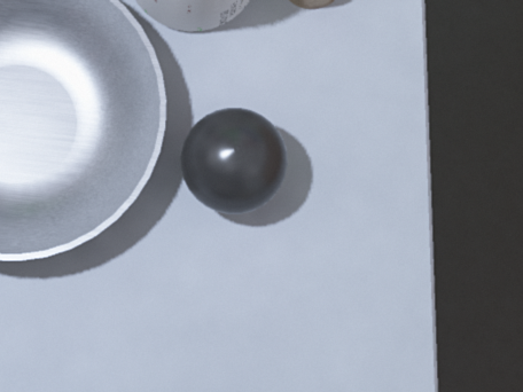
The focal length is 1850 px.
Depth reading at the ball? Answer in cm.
95.1 centimeters
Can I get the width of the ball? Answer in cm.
5.5 centimeters
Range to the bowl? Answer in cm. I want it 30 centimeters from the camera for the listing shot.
100.7 centimeters
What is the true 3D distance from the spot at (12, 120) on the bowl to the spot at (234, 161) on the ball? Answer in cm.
13.4 centimeters
